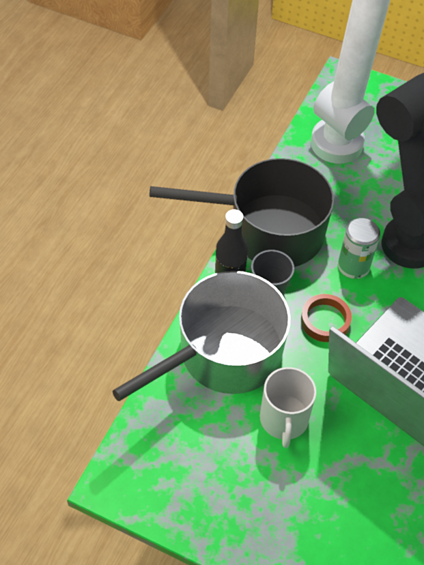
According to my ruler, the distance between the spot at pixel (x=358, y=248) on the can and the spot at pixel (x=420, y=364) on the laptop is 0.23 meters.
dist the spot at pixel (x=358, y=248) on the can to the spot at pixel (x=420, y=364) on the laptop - 0.23 meters.
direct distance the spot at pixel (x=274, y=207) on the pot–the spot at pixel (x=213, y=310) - 0.27 meters.
